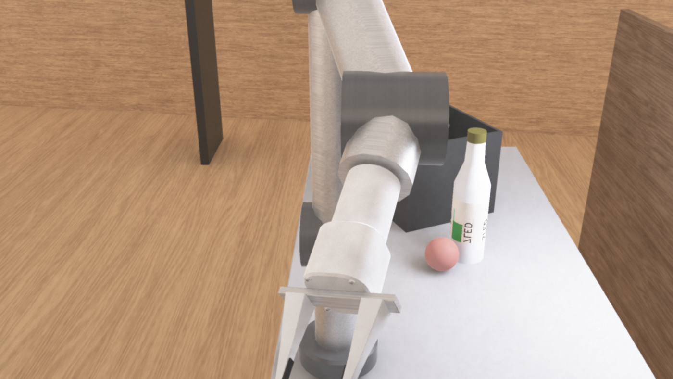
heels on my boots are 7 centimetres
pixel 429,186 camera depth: 119 centimetres
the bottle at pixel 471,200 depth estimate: 106 centimetres
